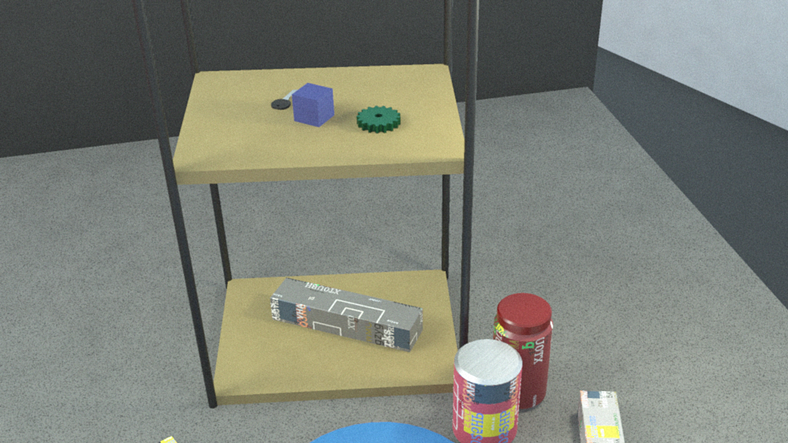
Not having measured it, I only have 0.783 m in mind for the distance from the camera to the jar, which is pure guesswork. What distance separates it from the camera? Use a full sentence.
Relative to the camera, the jar sits at a depth of 1.078 m.
